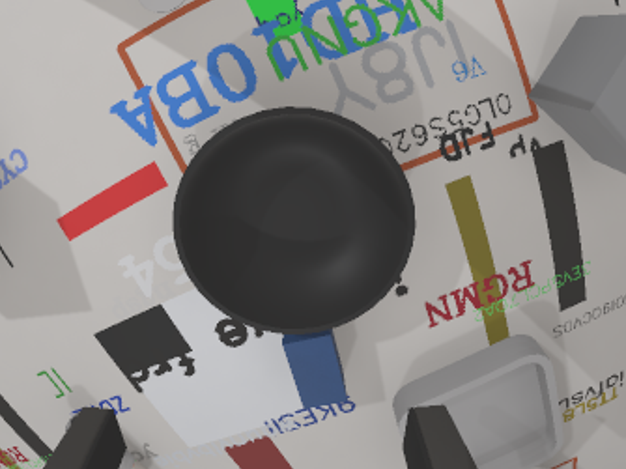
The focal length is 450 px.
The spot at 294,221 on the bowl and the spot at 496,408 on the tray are 185 mm apart.
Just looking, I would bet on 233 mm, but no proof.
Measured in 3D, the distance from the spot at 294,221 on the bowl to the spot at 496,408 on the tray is 185 mm.
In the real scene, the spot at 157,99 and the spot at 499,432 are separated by 296 mm, point to point.
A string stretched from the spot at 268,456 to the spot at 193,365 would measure 90 mm.
